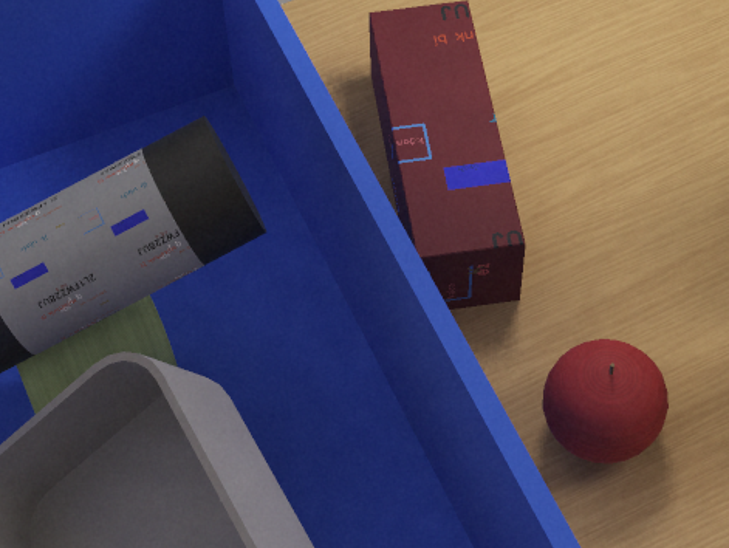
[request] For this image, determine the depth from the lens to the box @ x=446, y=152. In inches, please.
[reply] 44 inches
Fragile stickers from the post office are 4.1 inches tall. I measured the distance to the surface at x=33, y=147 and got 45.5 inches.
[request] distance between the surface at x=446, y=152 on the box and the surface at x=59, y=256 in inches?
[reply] 10.8 inches
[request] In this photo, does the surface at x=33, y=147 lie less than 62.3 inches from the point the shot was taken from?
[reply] yes
